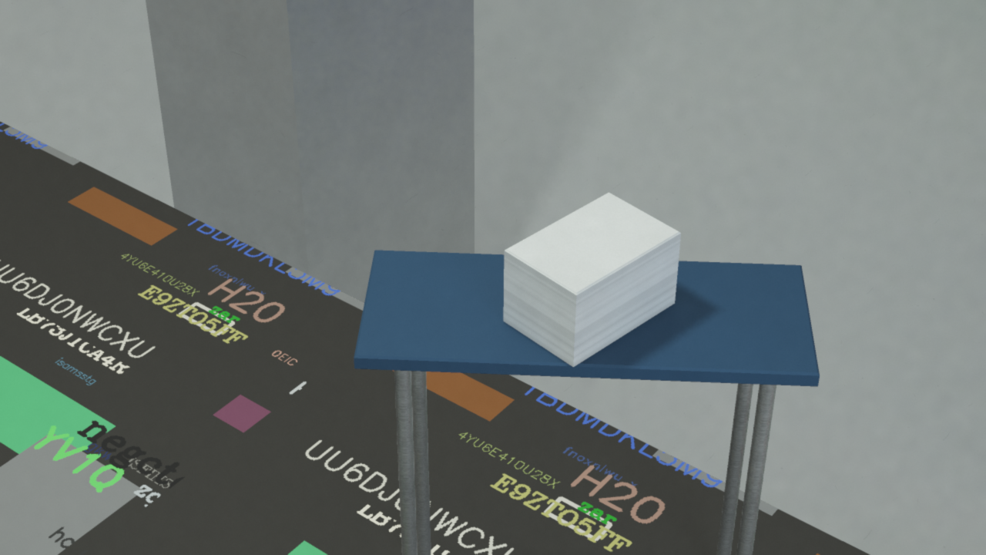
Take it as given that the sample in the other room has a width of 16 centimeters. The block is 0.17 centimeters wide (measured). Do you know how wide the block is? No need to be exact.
It looks closer to 6 centimeters, so I'd double-check that 0.17 centimeters.
